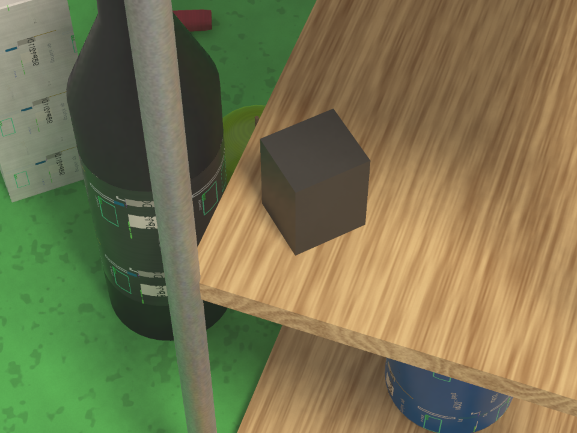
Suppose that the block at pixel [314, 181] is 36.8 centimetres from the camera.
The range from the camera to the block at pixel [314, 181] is 36.8 centimetres.
